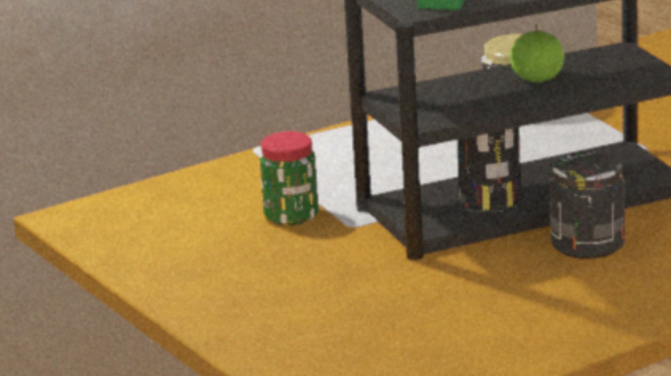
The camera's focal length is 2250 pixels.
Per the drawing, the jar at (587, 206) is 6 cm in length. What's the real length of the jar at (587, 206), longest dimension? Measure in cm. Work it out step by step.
Physical size = 6.0 cm, as given
No estimate is needed, so the answer is 6.0 cm.
